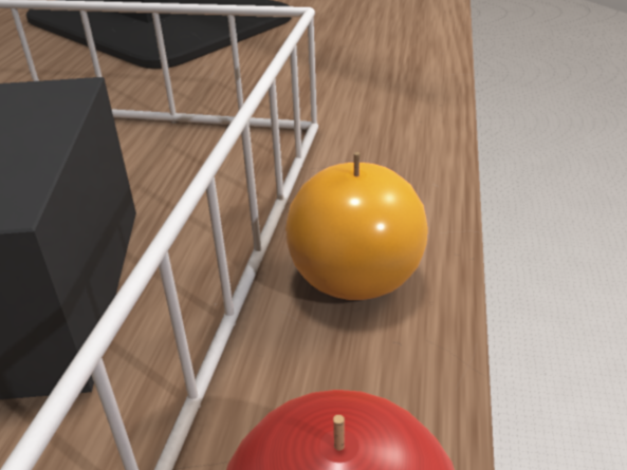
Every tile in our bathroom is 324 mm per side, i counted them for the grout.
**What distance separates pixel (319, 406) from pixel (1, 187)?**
138 mm.

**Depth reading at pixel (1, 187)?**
226 mm.

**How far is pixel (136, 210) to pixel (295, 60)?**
118 mm.

